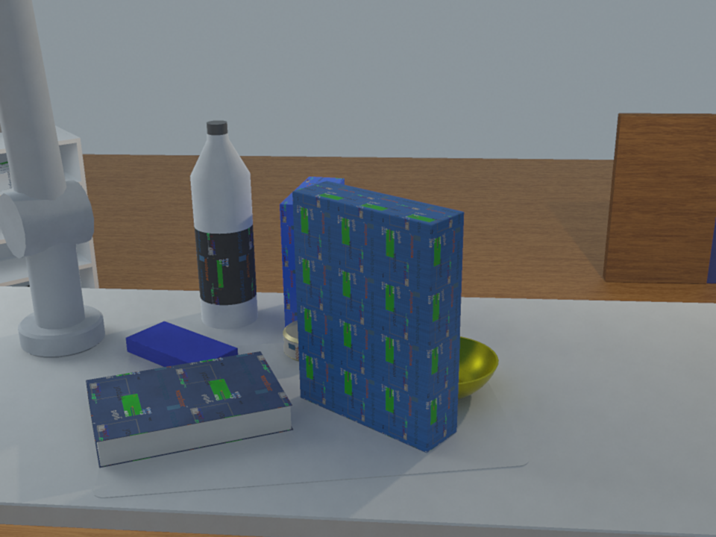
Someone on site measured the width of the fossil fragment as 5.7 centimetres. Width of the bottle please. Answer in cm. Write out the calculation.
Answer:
Distance from the camera ≈ 132.7 cm
Edges: (195, 226), (252, 222)
Apparent size = √((252 − 195)² + (226 − 222)²) = 57 px
Focal length ≈ 890 px
Actual size = distance from the camera × apparent size / focal length = 132.7 × 57 / 890 = 8.5 cm
